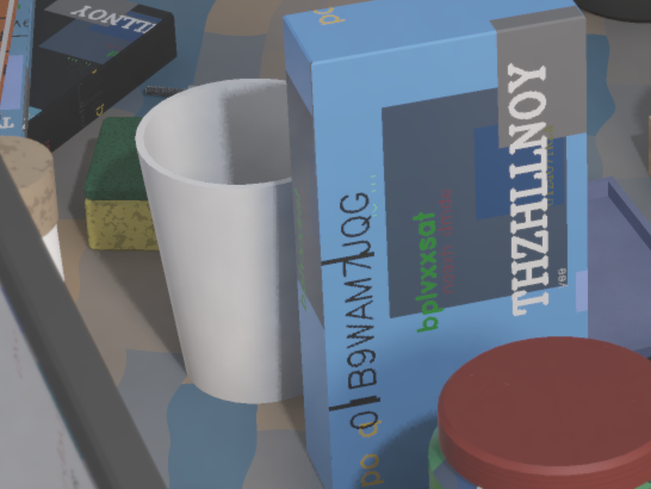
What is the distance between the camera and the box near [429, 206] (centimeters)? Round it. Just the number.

127

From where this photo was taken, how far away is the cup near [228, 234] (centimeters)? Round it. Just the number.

133

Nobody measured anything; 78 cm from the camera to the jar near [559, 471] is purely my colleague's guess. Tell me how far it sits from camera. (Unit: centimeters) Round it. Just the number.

114

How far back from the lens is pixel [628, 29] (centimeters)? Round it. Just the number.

163

